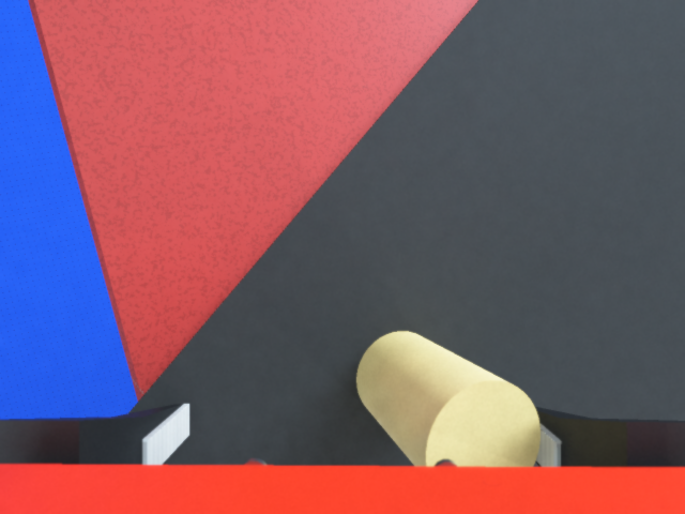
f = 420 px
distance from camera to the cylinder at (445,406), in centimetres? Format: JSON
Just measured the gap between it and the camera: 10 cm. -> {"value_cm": 10}
